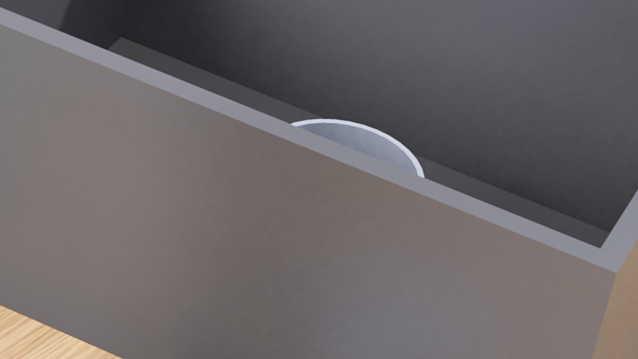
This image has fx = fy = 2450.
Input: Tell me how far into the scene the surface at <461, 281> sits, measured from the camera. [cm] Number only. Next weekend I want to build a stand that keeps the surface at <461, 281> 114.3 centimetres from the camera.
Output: 112.4
